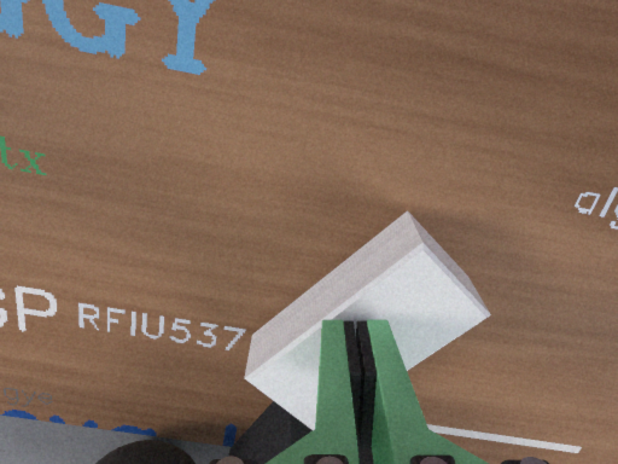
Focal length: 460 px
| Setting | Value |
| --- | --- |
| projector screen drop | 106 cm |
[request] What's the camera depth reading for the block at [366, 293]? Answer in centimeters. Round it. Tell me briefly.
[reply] Looks like 11 cm.
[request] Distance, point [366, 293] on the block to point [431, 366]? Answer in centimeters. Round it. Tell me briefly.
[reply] About 5 cm, straight-line.
